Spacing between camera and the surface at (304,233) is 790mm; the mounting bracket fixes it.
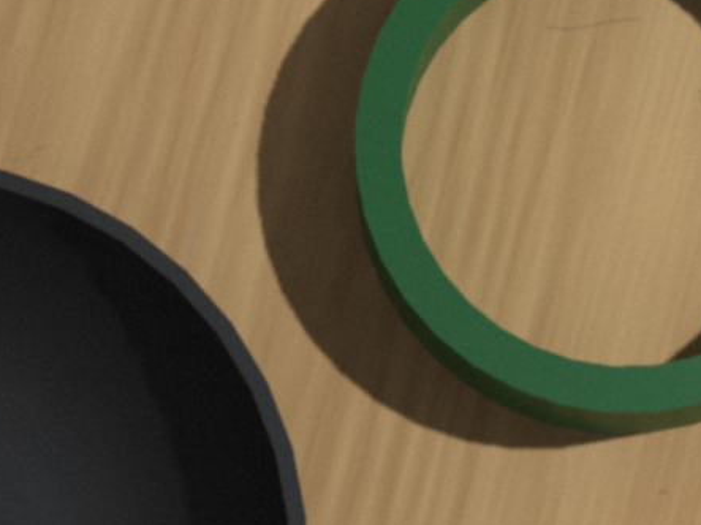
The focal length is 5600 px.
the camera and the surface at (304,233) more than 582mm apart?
yes
